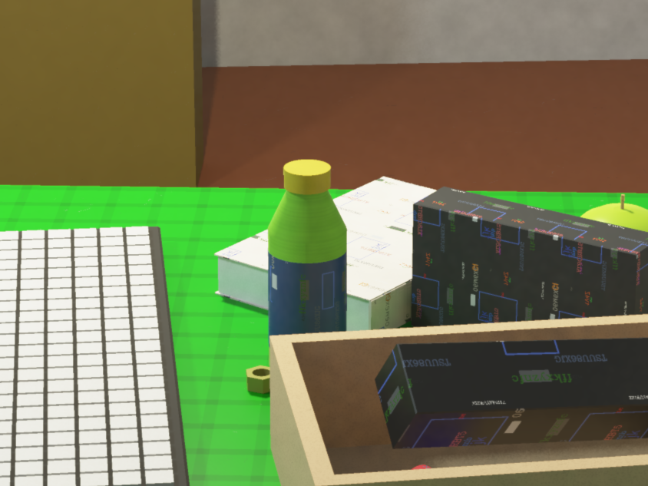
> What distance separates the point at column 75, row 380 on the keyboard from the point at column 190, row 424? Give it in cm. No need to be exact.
approx 8 centimetres
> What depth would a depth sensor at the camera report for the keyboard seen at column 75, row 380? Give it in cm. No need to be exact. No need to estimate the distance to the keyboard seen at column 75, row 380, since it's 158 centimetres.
The camera is 158 centimetres from the keyboard seen at column 75, row 380.
